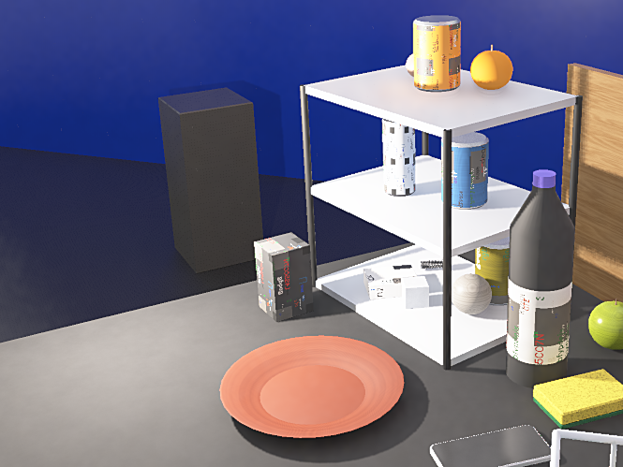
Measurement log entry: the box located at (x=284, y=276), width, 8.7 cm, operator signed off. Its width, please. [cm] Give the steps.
True size = 8.7 cm (as stated)
No estimate is needed, so the answer is 8.7 cm.
